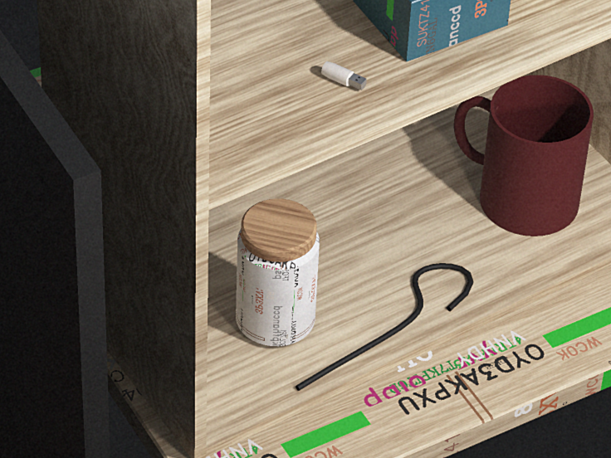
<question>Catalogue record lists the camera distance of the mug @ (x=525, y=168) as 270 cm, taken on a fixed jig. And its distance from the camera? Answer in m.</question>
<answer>2.7</answer>
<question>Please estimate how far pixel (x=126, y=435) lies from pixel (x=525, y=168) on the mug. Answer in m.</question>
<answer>1.18</answer>
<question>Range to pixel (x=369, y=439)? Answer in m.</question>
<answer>2.58</answer>
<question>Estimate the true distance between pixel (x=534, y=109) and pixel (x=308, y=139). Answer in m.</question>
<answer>0.5</answer>
